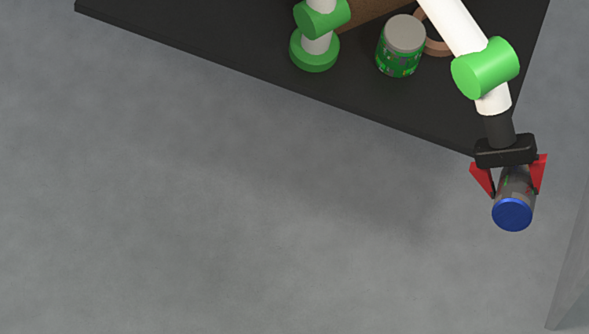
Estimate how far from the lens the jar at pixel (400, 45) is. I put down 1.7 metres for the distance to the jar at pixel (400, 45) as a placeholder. 2.66 metres.
